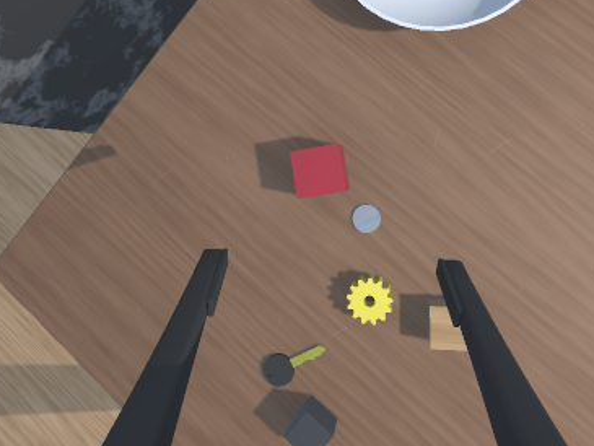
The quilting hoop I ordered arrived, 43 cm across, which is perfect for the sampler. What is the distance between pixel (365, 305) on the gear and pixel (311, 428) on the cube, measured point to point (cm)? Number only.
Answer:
10.3
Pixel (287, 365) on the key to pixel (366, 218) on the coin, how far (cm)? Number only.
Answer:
14
